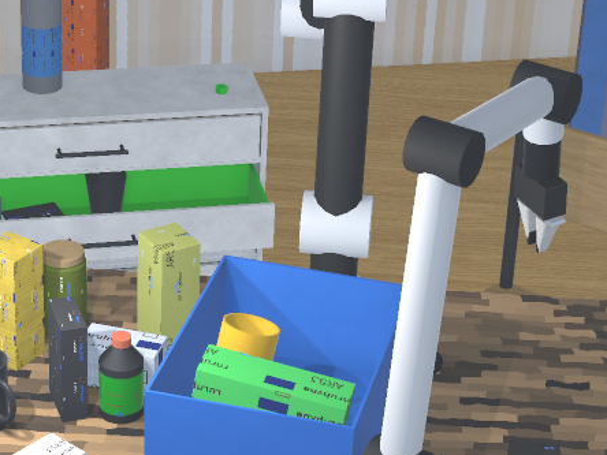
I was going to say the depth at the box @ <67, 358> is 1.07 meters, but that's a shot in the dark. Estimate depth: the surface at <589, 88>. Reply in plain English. Roughly 5.44 meters.
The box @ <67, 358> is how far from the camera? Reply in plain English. About 3.02 meters from the camera.
